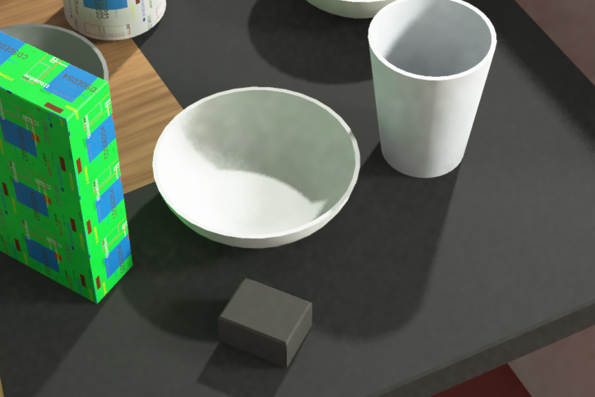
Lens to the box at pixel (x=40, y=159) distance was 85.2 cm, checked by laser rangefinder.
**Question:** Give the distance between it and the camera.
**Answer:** That's 85.2 cm.

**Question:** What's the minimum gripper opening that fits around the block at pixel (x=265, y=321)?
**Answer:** 5.2 cm wide.

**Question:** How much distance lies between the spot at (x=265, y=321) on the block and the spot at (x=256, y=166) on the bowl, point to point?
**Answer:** I get 15 cm.

